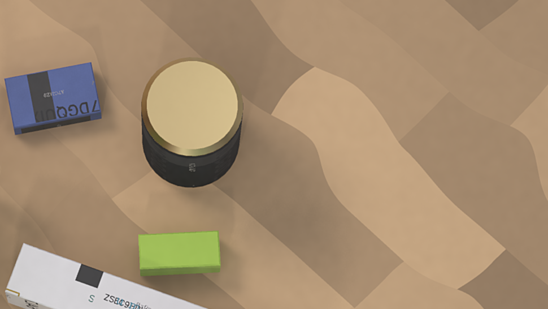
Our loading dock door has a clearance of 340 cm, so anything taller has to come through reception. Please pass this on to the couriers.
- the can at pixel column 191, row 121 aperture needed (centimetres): 7
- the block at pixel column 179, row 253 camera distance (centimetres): 207
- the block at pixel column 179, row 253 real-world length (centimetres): 6
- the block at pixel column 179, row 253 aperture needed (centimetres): 3
